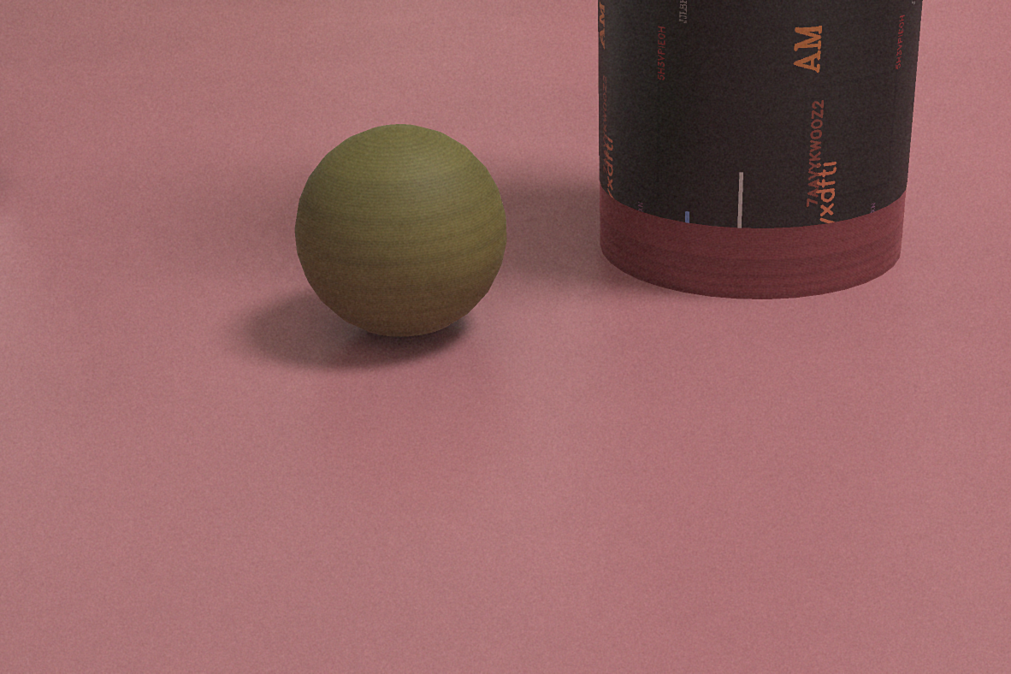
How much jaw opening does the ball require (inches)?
1.5 in
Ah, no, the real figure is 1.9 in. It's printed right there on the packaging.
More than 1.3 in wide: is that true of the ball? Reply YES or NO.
YES
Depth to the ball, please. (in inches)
12.6 in
